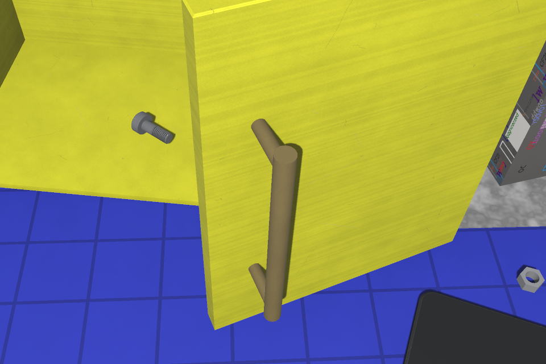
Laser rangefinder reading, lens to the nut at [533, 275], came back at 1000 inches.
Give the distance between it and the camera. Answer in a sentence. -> It looks closer to 19.3 inches, so I'd double-check that 1000 inches.
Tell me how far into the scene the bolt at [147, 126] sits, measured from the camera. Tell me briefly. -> About 21.7 inches.
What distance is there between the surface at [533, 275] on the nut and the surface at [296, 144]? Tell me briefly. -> Around 10.4 inches.
